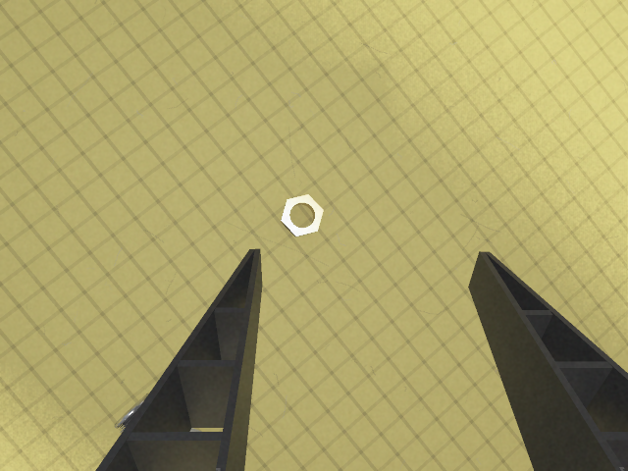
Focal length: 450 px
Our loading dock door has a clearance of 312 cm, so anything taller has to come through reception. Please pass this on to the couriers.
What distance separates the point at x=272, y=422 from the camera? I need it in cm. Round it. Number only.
19
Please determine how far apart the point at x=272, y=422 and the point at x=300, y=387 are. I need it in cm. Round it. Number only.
2
